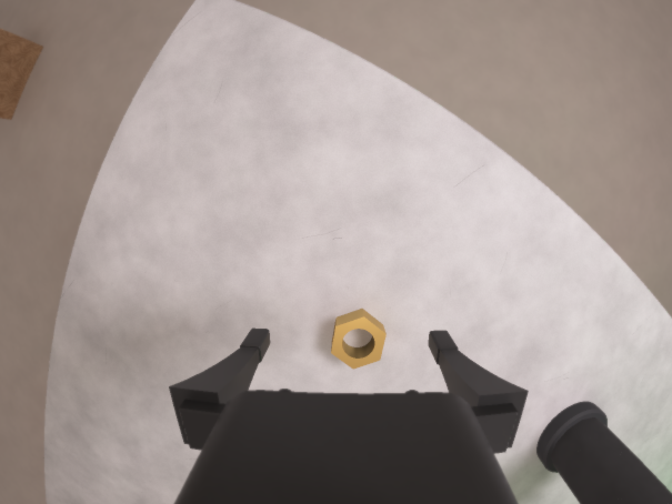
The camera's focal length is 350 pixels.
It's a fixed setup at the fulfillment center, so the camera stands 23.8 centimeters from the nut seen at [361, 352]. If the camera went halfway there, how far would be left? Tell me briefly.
Going by the figure you gave, it's 11.9 centimeters.

